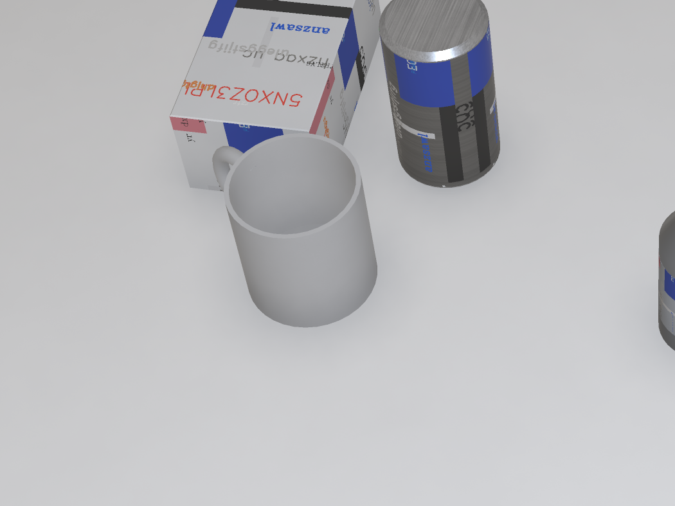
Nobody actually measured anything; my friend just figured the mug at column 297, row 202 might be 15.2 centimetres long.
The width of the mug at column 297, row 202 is 7.8 centimetres.
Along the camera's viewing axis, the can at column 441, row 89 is 113.8 centimetres out.
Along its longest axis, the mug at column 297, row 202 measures 11.6 centimetres.
